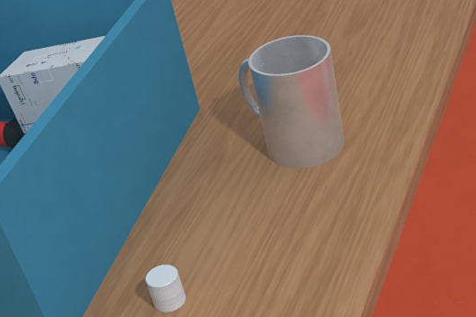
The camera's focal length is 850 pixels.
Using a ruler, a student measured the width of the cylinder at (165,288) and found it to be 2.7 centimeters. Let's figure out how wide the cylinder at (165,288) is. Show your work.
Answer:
True size = 2.7 cm (your figure)
Answer: 2.7 cm
